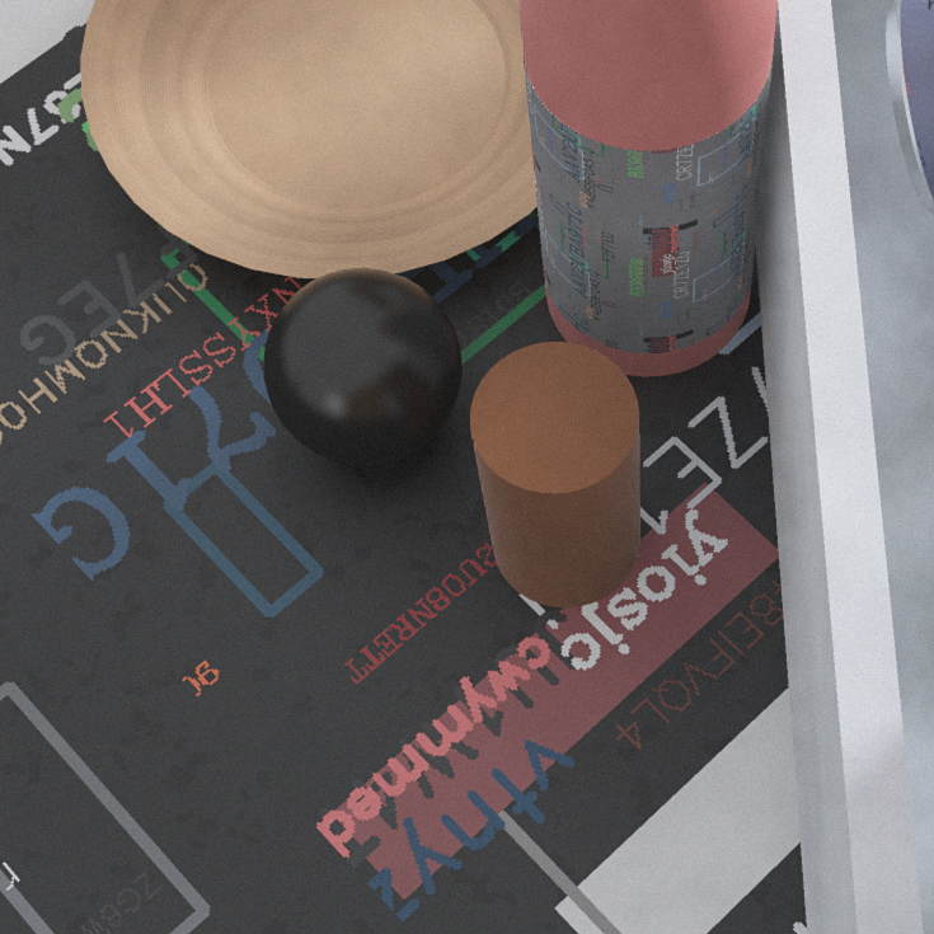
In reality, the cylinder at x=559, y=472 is 42 mm wide.
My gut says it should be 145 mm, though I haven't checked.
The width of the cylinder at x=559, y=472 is 42 mm.
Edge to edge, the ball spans 55 mm.
